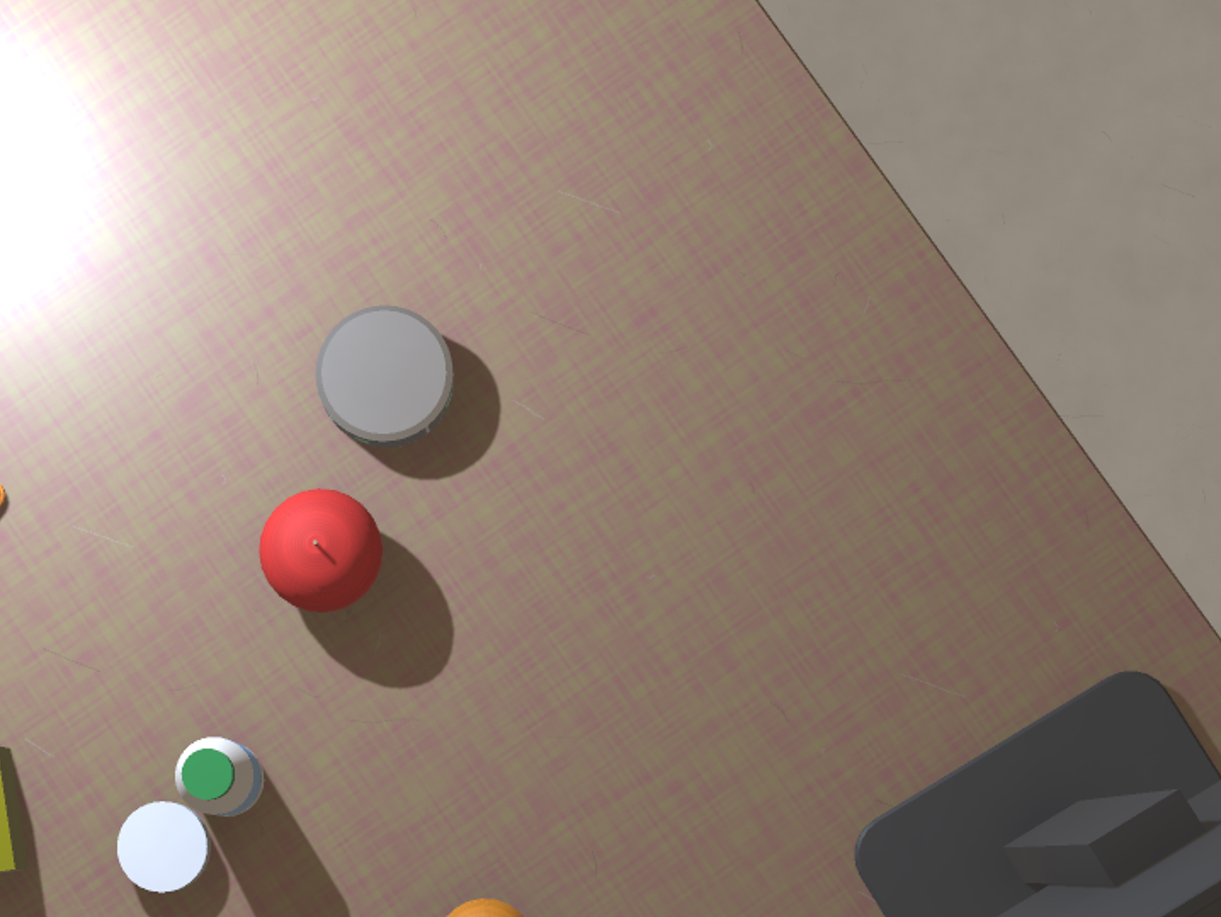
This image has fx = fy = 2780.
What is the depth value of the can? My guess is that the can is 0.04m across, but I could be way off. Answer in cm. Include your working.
True size ≈ 8.4 cm
Edges: (317, 376), (453, 376)
Size in pixels = 453 - 317 = 136 px
Distance from the camera = focal length × true size / size in pixels = 2780 × 8.4 / 136 = 171.7 cm
